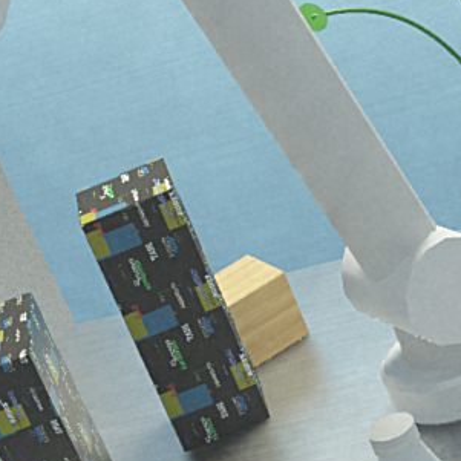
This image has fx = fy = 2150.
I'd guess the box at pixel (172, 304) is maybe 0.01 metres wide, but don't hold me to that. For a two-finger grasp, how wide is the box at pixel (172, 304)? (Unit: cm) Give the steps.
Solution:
Depth: about 159.7 cm
Edge pixels: (126, 325), (218, 285)
Size in the image = sqrt((218 - 126)^2 + (325 - 285)^2) = 100 px
Actual size = depth * size in the image / focal length = 159.7 * 100 / 2150 = 7.4 cm
